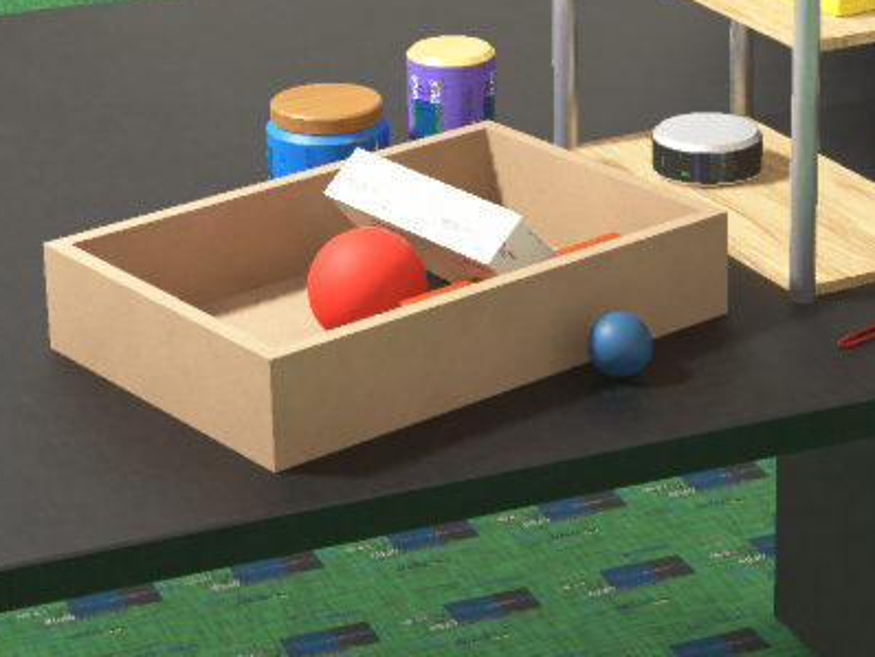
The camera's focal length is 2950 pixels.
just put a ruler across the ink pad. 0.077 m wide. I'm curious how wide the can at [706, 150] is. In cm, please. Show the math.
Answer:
Depth ≈ 225.7 cm
Opposite edges: (654, 150), (761, 150)
Apparent size = 761 - 654 = 107 px
Physical size = depth · apparent size / focal length = 225.7 · 107 / 2950 = 8.2 cm
